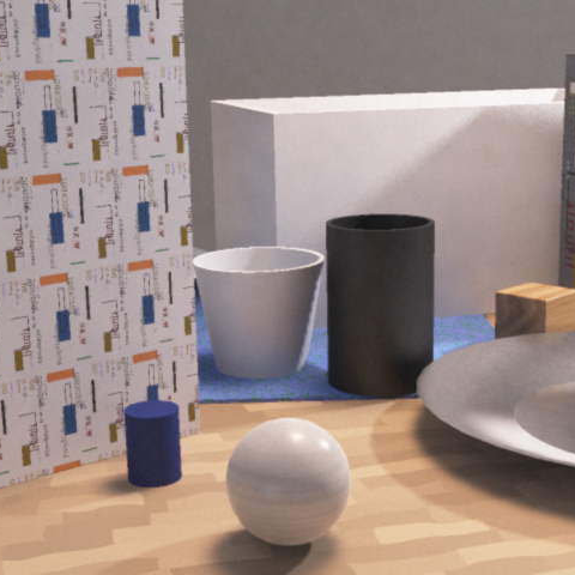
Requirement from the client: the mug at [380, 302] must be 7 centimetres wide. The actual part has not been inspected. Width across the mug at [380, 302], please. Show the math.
Depth ≈ 68.4 cm
Opposite edges: (327, 304), (433, 304)
Size in the image = 433 - 327 = 106 px
Focal length ≈ 1070 px
Real size = depth * size in the image / focal length = 68.4 * 106 / 1070 = 6.8 cm
